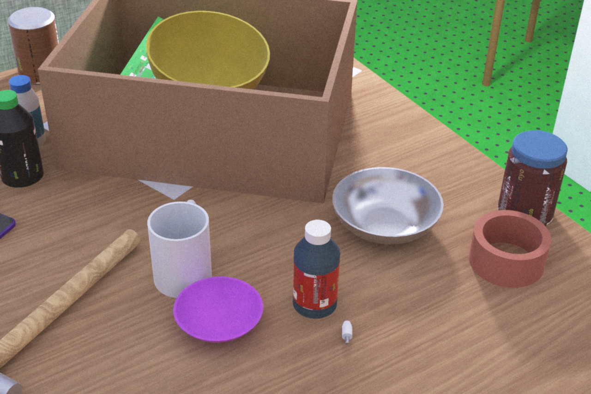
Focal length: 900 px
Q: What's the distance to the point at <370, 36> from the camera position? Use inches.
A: 132.5
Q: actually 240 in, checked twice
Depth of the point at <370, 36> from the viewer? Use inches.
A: 240
